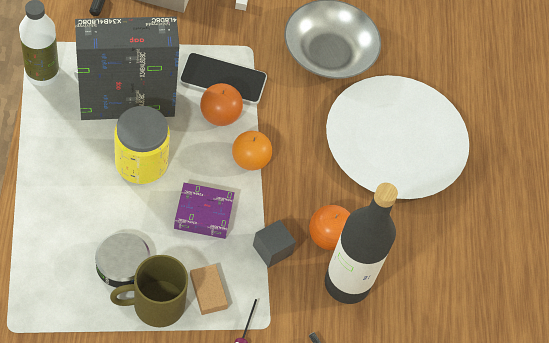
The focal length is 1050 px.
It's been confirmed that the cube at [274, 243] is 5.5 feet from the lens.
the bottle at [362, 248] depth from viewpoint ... 5 feet.
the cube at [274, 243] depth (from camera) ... 5.5 feet.
